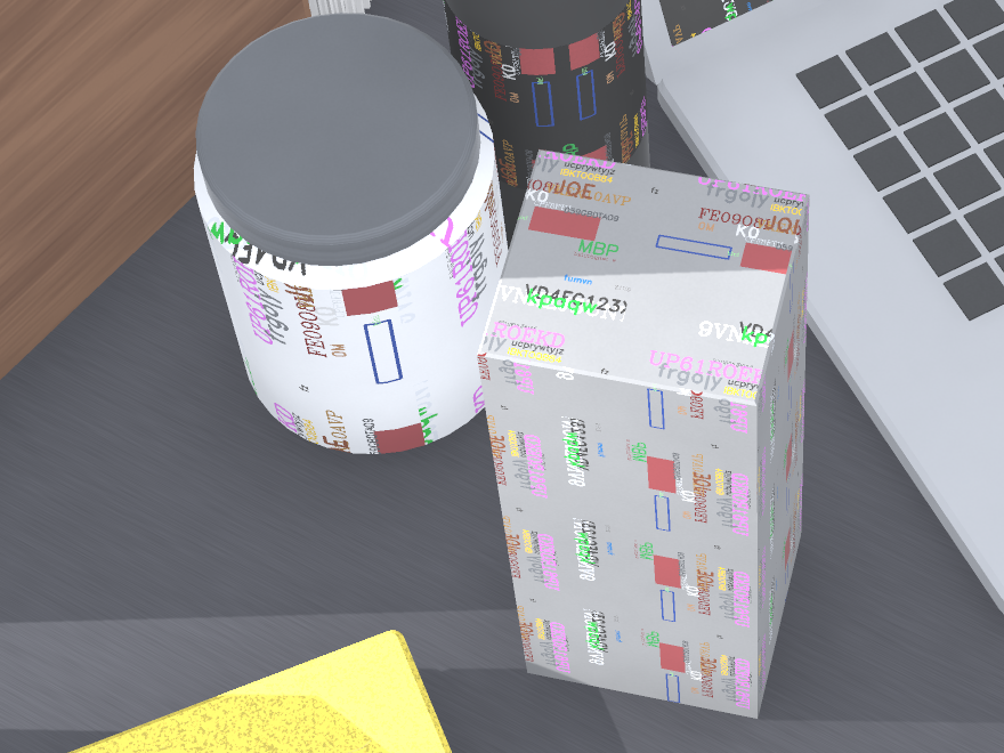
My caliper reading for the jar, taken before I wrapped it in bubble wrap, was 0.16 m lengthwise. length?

Along its longest axis, the jar measures 0.16 m.

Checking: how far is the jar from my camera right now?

The jar has a depth from the camera of 0.967 m.

